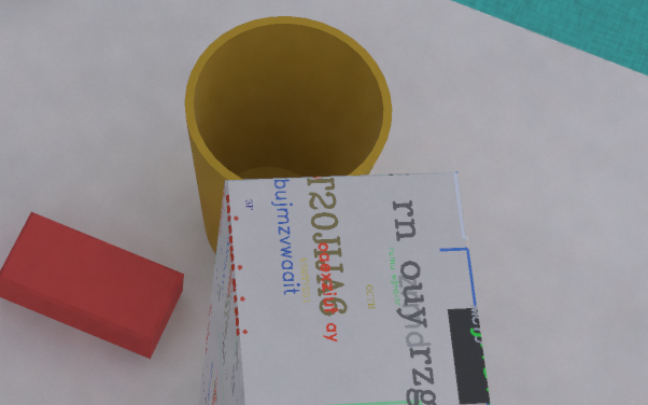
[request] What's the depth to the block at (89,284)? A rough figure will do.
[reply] Approx. 69 centimeters.
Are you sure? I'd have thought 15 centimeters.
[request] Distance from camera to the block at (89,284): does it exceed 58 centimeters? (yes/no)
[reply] Yes.
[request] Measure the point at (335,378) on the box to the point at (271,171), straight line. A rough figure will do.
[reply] Approx. 24 centimeters.
